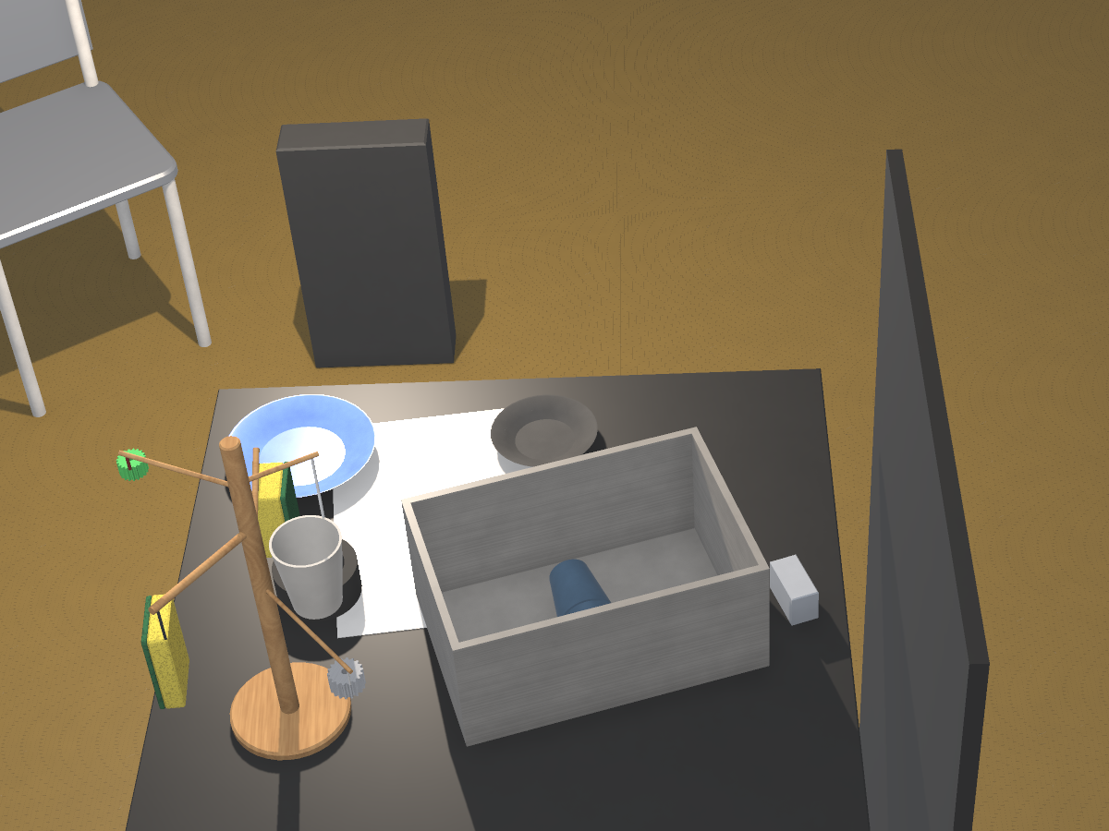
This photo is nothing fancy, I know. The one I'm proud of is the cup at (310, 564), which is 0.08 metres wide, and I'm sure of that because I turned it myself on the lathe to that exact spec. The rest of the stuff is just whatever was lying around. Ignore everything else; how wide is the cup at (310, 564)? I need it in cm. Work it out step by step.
Physical size = 8.0 cm (given)
No estimate is needed, so the answer is 8.0 cm.
